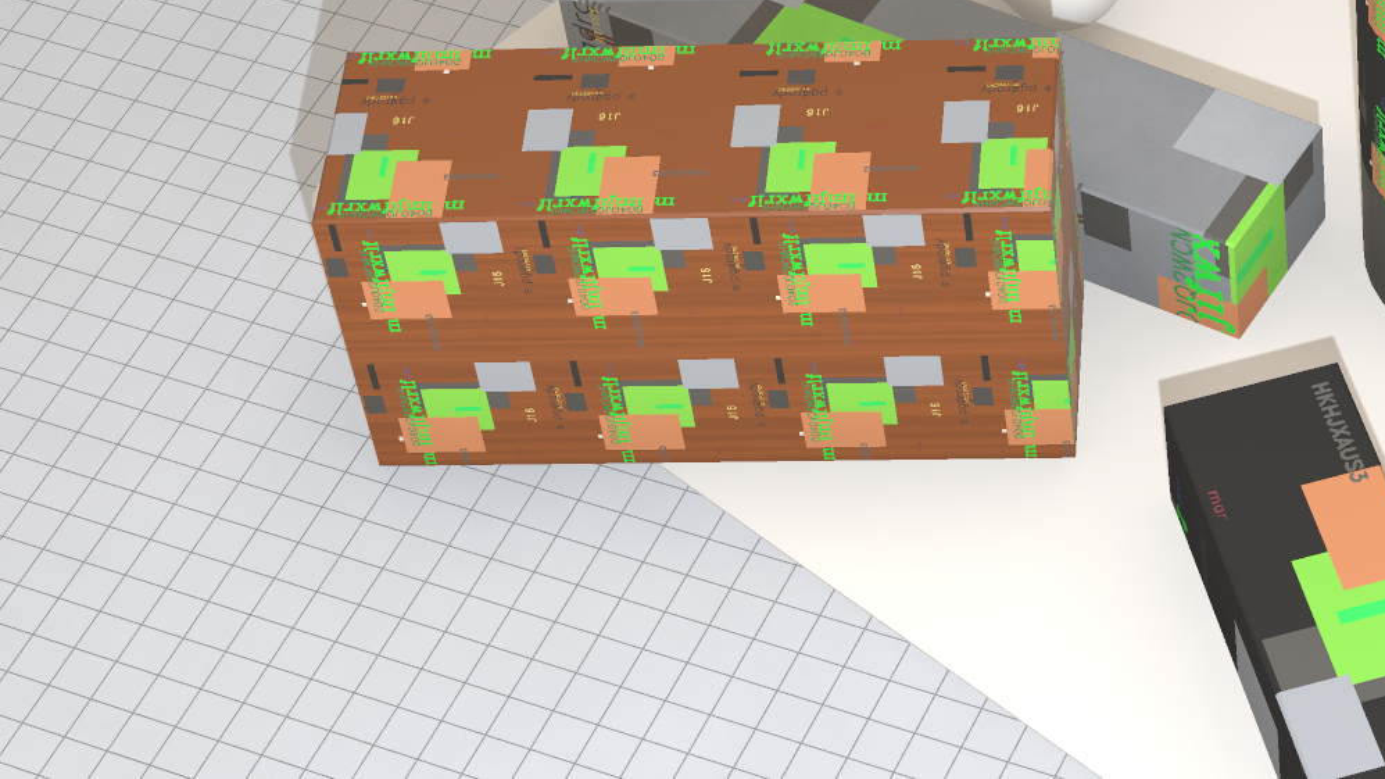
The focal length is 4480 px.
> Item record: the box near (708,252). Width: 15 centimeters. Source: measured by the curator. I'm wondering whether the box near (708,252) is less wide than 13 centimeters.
No
